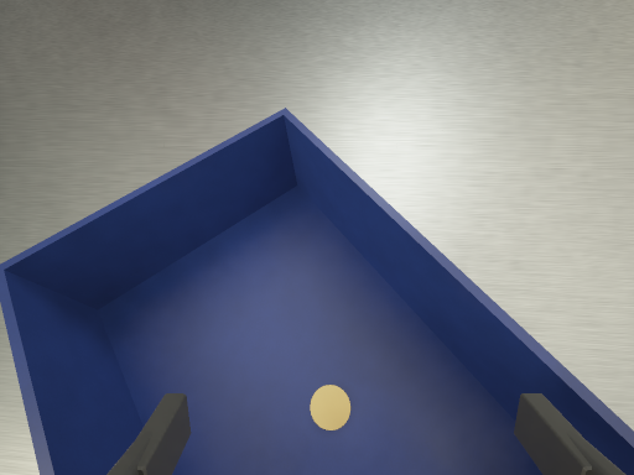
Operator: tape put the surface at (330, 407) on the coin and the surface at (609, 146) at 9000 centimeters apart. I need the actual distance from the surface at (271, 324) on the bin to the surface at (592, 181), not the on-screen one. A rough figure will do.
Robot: roughly 25 centimeters
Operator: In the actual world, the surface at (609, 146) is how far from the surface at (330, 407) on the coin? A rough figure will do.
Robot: I think there's been a mix-up: it looks like 29 centimeters, not 9000 centimeters.
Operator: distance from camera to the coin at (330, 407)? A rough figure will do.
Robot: roughly 18 centimeters
